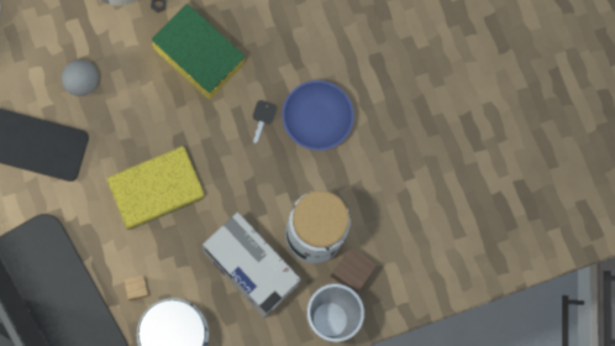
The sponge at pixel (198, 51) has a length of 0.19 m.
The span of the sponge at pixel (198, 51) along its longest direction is 0.19 m.
